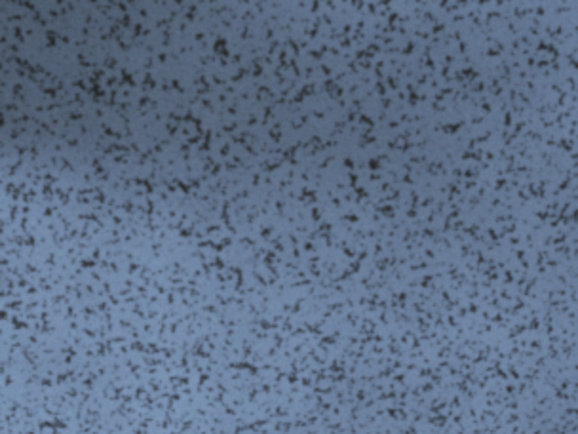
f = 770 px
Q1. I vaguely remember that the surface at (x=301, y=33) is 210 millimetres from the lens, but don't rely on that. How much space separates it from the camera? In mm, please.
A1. 222 millimetres

